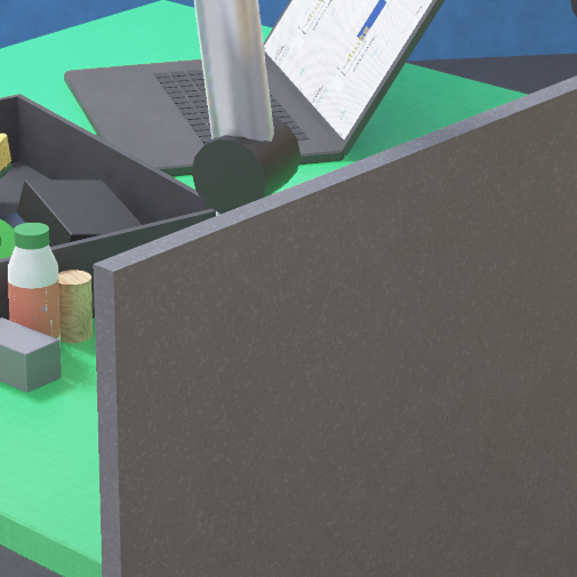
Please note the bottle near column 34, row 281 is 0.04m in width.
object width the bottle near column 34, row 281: 0.04m
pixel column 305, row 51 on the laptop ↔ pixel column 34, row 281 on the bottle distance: 0.72m
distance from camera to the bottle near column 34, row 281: 1.99m
